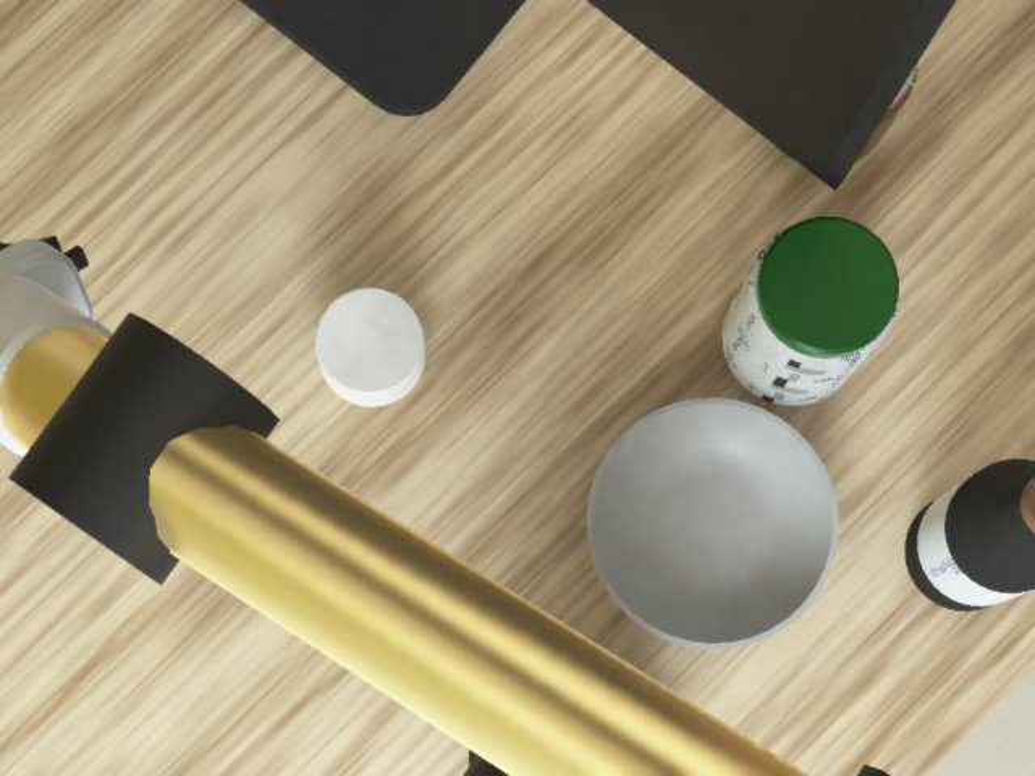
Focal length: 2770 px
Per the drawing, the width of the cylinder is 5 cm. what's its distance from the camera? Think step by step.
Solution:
Physical size = 5.0 cm (your figure)
Edge pixels: (316, 345), (424, 345)
Size in pixels = 424 - 316 = 108 px
Depth = focal length * physical size / size in pixels = 2770 * 5.0 / 108 = 128.2 cm
